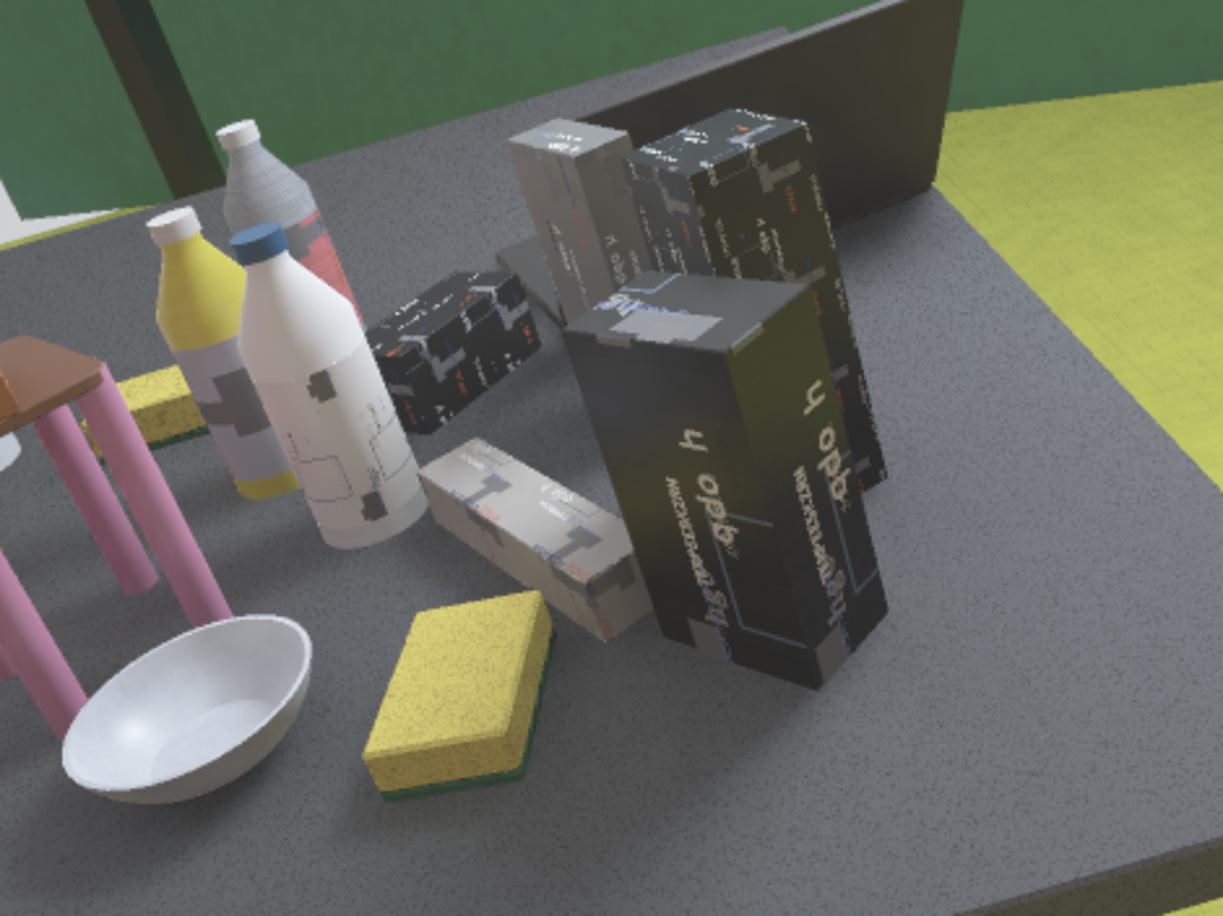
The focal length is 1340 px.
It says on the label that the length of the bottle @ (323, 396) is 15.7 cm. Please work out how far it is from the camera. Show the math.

Physical span = 15.7 cm (from the question)
Edge pixels: (251, 230), (387, 537)
Span in pixels = √((387 − 251)² + (537 − 230)²) = 336 px
Distance from the camera = focal length × physical span / span in pixels = 1340 × 15.7 / 336 = 62.6 cm
